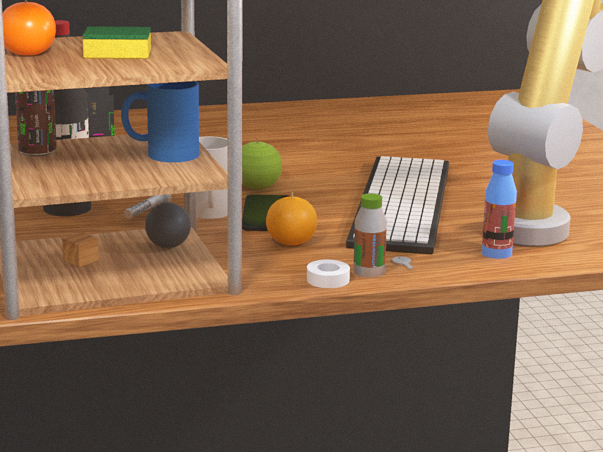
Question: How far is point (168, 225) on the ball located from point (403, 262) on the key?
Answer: It comes to 1.1ft.

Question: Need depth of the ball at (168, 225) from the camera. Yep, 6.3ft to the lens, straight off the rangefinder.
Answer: No need to estimate: it's 6.3ft.

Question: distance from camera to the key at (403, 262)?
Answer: It's 6.4ft away.

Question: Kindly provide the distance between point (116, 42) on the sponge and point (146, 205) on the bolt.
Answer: Straight line: 1.3ft.

